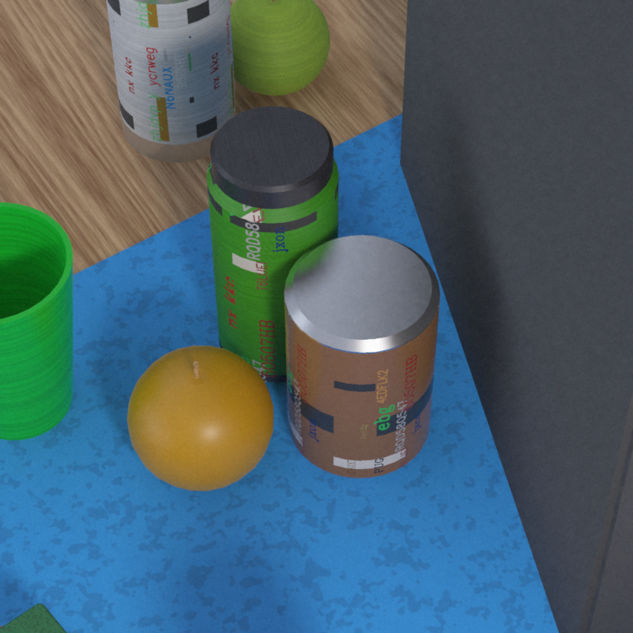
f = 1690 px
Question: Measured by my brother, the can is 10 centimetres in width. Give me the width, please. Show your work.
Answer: True size ≈ 10.0 cm (your figure)
There's nothing to calculate: the width is 10.0 cm.
